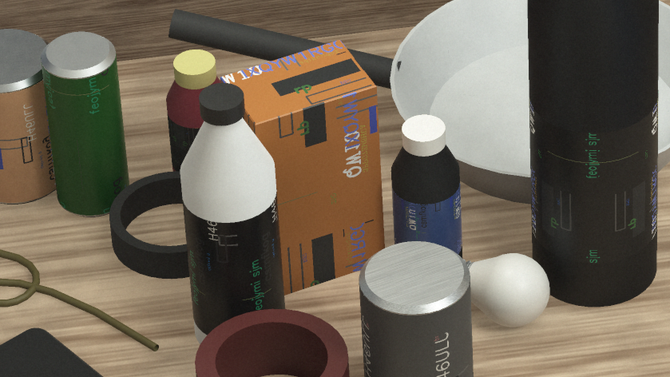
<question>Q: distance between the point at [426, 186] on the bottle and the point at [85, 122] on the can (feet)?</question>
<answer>0.8 ft</answer>
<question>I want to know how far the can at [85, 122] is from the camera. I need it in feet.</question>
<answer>9.1 ft</answer>
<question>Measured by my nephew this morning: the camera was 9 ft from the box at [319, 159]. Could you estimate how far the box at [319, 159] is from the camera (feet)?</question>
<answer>9 ft</answer>
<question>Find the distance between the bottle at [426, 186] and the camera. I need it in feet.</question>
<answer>9 ft</answer>
